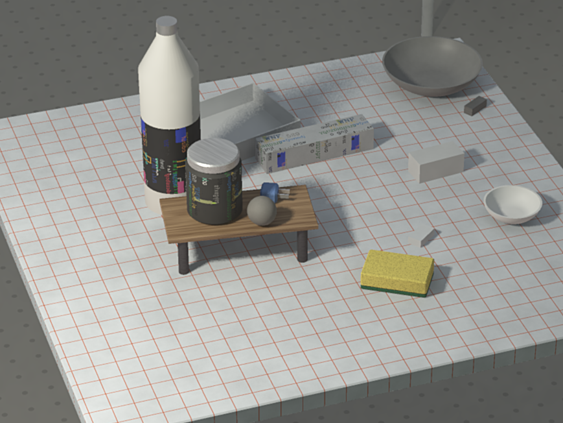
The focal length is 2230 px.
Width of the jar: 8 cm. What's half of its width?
4 cm

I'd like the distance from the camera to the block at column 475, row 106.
361 cm

